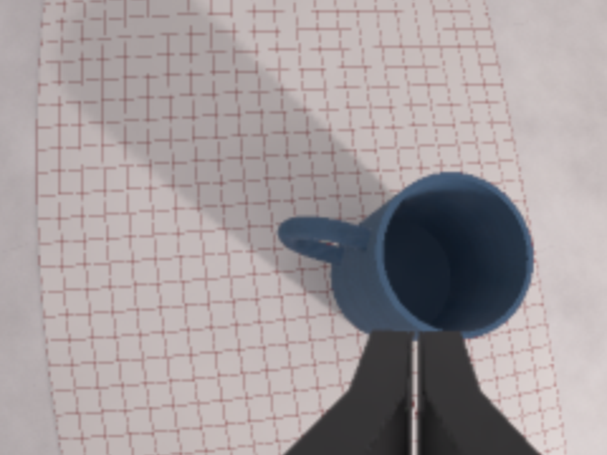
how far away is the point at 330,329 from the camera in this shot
34.9cm

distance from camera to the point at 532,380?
36cm

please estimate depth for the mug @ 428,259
36cm

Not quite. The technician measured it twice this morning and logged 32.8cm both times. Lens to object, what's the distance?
32.8cm

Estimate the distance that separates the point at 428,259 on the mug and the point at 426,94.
9.3cm

